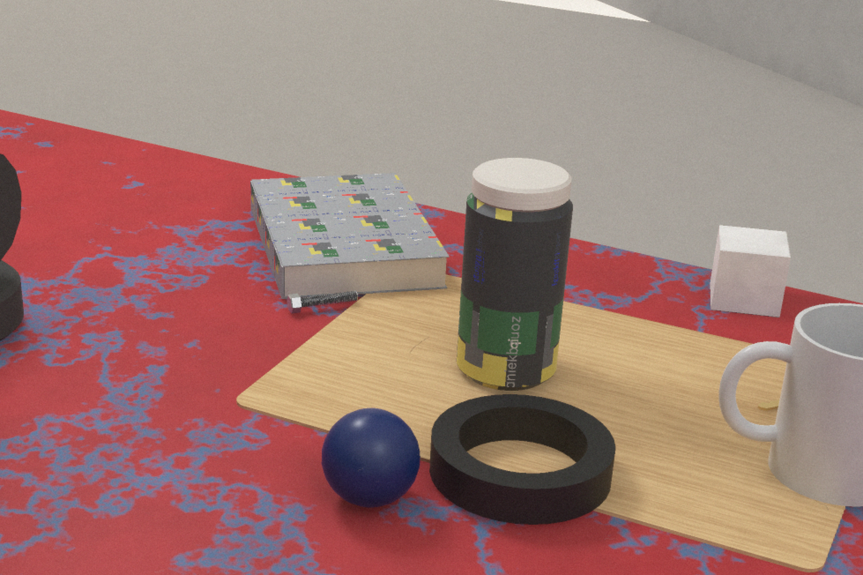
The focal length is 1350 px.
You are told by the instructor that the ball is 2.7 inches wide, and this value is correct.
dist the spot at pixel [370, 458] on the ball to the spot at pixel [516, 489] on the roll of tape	4.1 inches
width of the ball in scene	2.7 inches
